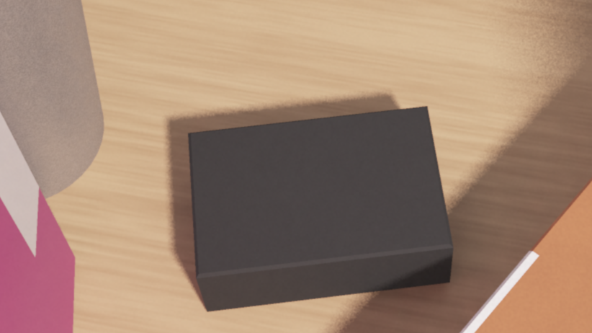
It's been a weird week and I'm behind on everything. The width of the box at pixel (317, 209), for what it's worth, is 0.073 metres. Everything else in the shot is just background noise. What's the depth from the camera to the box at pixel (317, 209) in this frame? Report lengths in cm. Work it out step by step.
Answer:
Real span = 7.3 cm (given)
Opposite edges: (193, 223), (442, 193)
Apparent span = sqrt((442 - 193)^2 + (223 - 193)^2) = 251 px
Focal length: about 1160 px
Depth = focal length * real span / apparent span = 1160 * 7.3 / 251 = 33.7 cm
